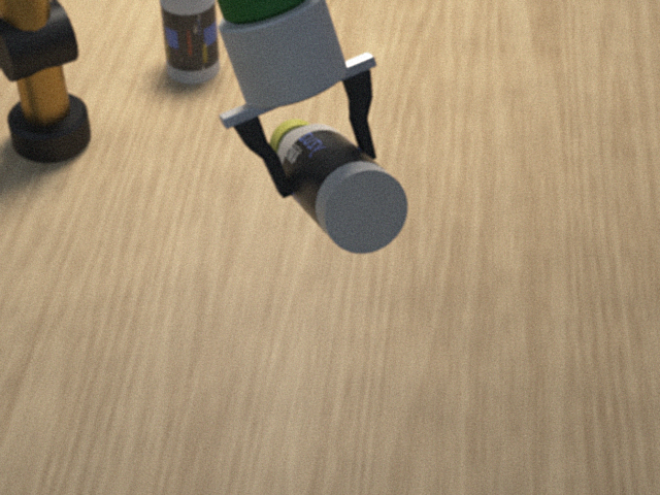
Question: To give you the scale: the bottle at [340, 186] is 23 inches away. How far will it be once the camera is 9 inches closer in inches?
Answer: 14 inches

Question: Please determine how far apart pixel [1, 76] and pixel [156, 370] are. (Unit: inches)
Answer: 16 inches

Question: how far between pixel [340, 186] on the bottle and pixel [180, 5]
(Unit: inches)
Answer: 23 inches

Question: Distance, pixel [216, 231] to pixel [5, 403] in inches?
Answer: 9 inches

